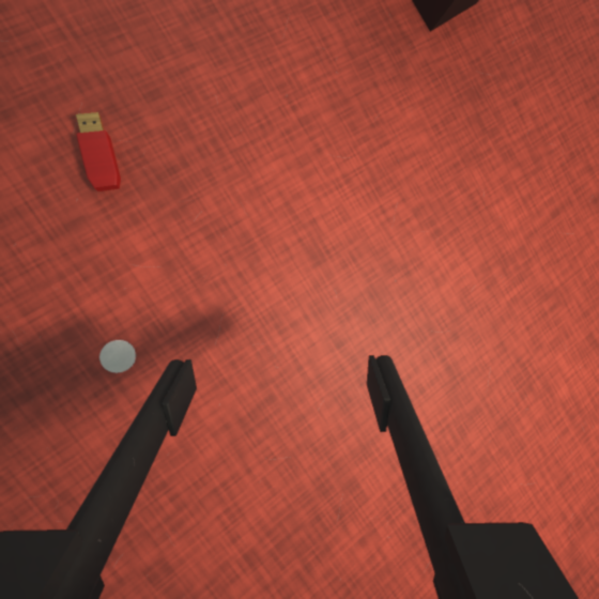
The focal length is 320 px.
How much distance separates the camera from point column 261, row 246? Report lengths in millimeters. 218 millimeters
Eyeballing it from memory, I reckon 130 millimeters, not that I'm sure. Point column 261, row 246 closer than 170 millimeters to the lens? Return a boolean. false
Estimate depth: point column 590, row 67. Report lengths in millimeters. 293 millimeters
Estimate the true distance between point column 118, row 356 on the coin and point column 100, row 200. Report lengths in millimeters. 95 millimeters
